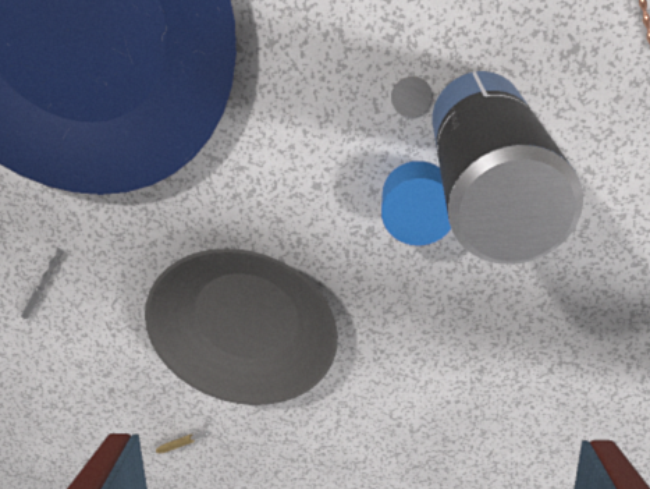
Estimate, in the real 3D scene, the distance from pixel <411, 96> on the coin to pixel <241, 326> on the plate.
It comes to 8.4 in.

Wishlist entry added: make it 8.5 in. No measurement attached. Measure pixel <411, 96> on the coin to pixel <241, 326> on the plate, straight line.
My estimate is 8.4 in.

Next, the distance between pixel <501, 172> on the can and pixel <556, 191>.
About 0.9 in apart.

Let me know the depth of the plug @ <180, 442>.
Depth: 19.9 in.

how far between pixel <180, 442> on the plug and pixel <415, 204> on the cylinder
Close to 12.3 in.

